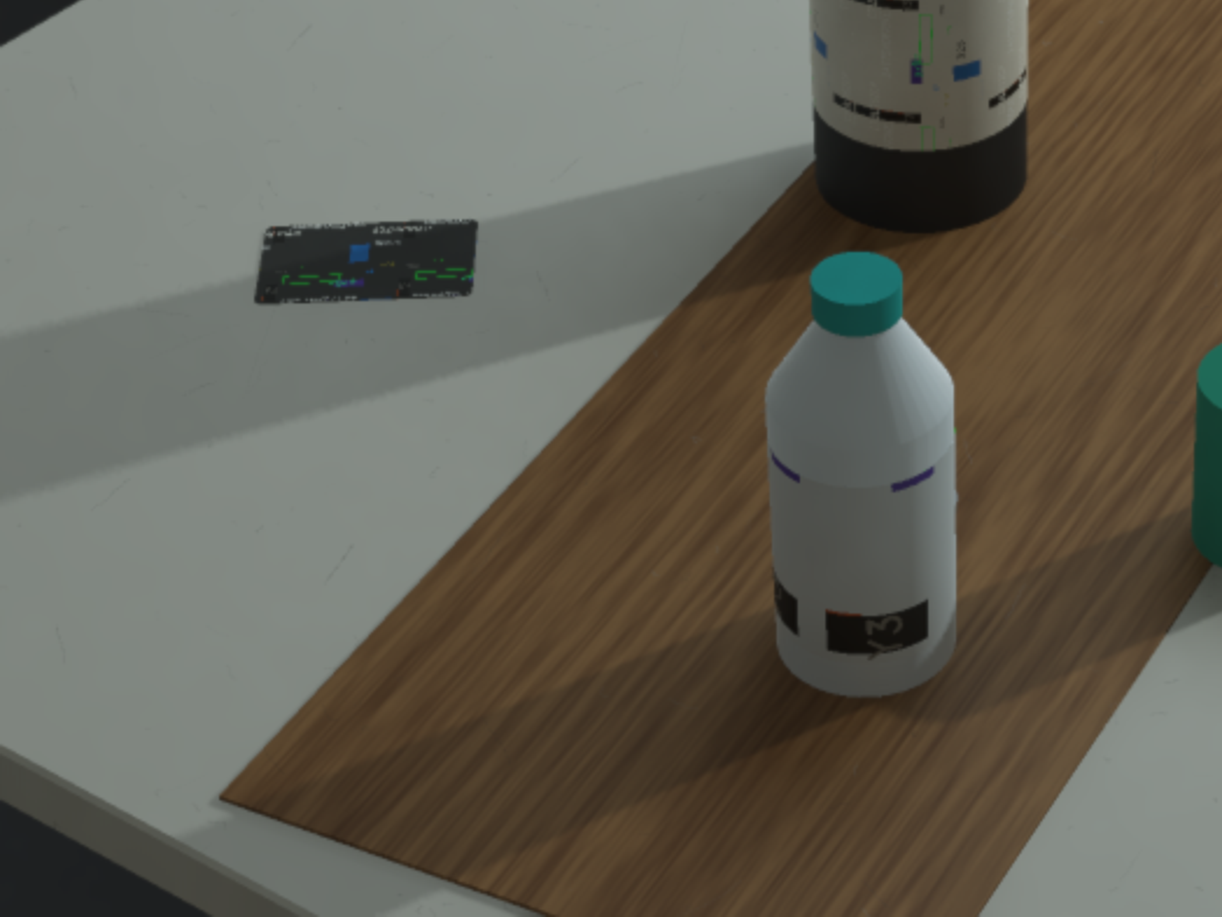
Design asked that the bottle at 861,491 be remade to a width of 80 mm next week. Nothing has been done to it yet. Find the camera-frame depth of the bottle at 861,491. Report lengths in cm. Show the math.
Real size ≈ 6.1 cm
Opposite edges: (770, 477), (951, 472)
Apparent size = sqrt((951 - 770)^2 + (477 - 472)^2) = 181 px
Focal length ≈ 3650 px
Depth = focal length * real size / apparent size = 3650 * 6.1 / 181 = 123.0 cm
